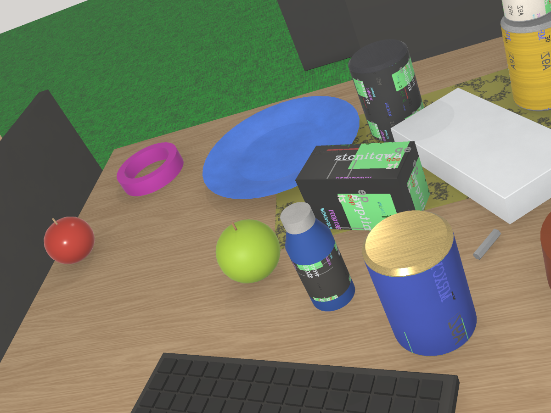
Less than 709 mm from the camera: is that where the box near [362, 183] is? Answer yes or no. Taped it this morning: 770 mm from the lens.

no

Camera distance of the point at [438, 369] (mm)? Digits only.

632

